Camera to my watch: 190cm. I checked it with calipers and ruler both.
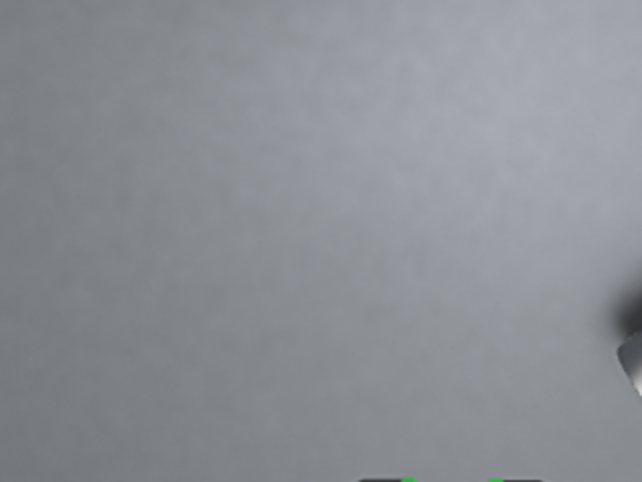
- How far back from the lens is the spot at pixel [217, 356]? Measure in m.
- roughly 0.231 meters
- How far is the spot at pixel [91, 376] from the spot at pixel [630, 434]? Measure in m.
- roughly 0.136 meters
